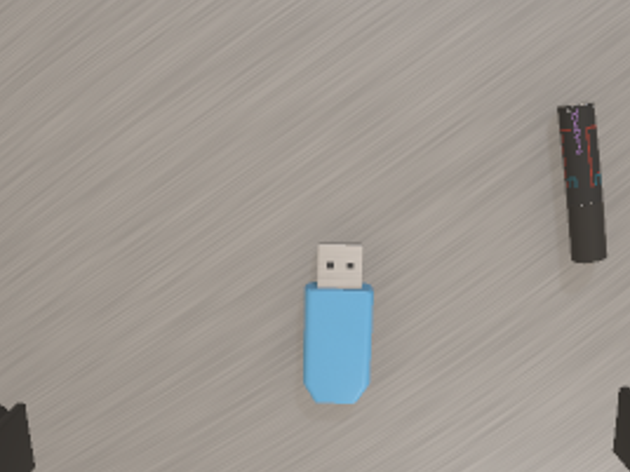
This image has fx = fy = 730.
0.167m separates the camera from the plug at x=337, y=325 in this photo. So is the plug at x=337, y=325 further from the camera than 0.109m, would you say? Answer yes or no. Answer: yes
